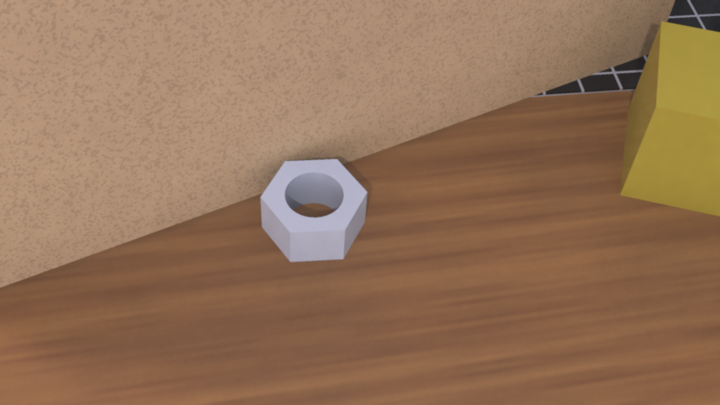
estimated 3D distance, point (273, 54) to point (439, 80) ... 76 millimetres
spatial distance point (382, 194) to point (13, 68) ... 144 millimetres
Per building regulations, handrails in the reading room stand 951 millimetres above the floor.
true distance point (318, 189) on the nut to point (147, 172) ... 63 millimetres
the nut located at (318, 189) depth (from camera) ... 341 millimetres
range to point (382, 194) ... 351 millimetres
